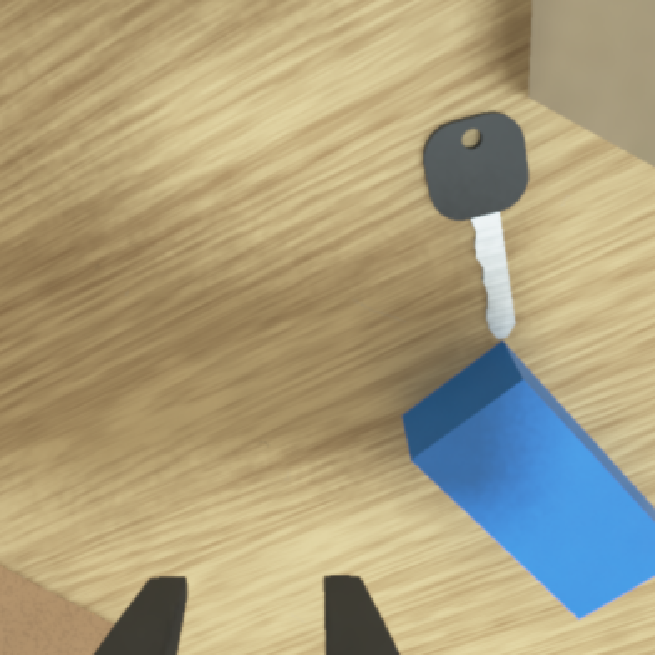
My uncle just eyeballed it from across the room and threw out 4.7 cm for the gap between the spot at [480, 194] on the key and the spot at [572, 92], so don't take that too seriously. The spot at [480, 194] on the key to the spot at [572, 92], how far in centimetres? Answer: 3.4 cm.
